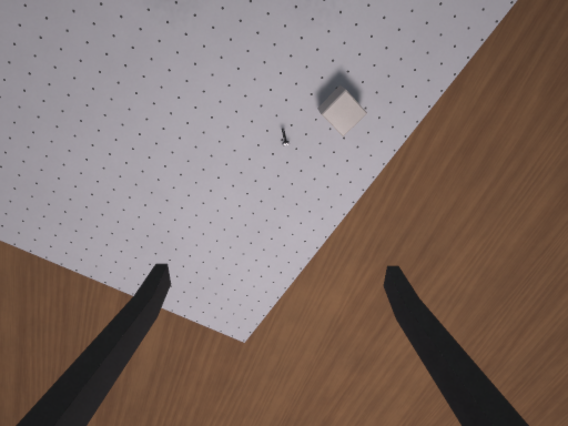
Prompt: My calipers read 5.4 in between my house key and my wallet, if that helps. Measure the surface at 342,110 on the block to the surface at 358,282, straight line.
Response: About 8.1 in

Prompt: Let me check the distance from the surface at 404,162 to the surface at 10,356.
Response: About 20.6 in

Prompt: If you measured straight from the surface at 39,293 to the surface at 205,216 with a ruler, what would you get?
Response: About 8.6 in

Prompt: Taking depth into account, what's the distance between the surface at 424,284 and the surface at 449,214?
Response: About 3.7 in

